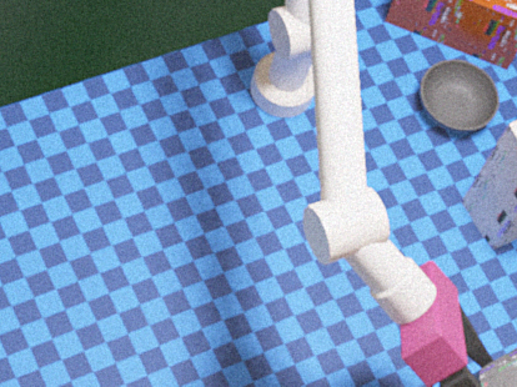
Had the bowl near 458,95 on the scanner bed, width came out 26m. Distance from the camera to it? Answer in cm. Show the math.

26m can't be right, so I'll go by the picture.
Real size ≈ 9.4 cm
Endpoints: (420, 95), (498, 95)
Size in the image = 498 - 420 = 78 px
Focal length ≈ 1640 px
Depth = focal length · real size / size in the image = 1640 · 9.4 / 78 = 197.6 cm
